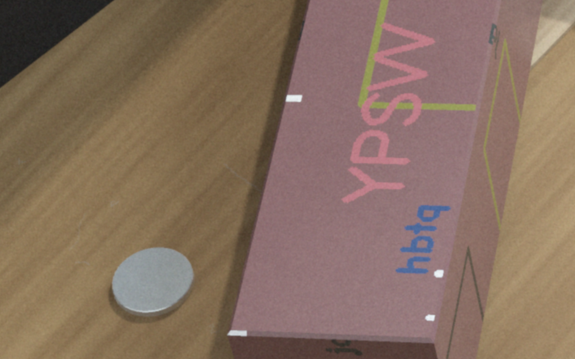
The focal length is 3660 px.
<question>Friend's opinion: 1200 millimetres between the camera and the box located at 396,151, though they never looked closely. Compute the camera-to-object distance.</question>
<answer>About 783 millimetres.</answer>
